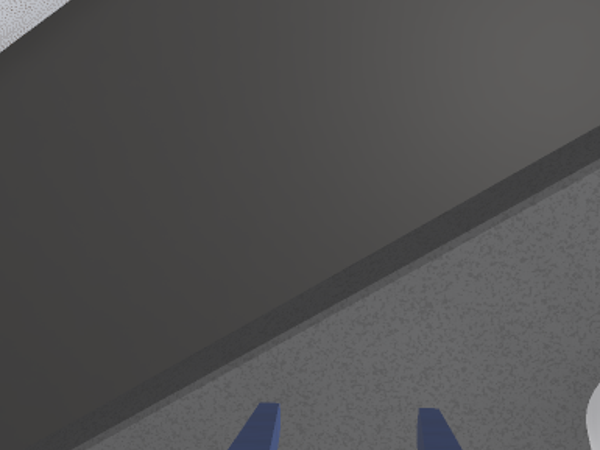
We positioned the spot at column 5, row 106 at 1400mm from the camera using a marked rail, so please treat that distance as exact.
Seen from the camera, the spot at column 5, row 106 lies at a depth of 1400mm.
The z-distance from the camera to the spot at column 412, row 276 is 272mm.
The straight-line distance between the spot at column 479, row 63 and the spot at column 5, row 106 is 856mm.
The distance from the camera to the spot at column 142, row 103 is 1369mm.
